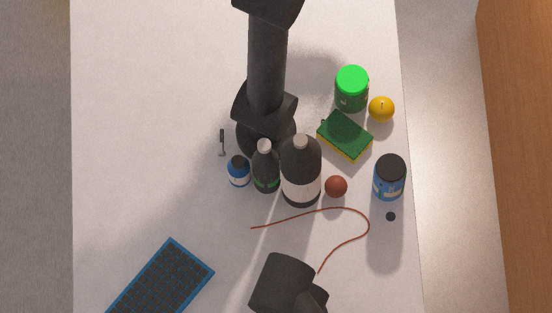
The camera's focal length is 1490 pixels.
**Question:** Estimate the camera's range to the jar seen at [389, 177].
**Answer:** 3.21 m

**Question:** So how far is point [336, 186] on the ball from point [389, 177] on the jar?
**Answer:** 0.14 m

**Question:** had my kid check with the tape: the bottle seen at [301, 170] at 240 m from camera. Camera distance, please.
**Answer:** About 3.1 m, going by the photo. Is 240 m a typo?

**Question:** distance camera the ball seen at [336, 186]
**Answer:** 3.29 m

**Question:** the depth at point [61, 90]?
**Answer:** 4.4 m

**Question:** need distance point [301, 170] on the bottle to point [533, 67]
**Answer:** 0.73 m

